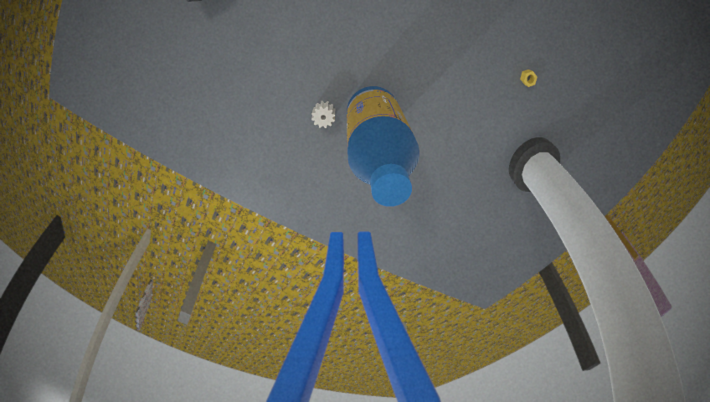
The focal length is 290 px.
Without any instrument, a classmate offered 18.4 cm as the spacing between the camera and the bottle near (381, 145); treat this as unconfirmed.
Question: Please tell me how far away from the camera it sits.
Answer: 21.9 cm

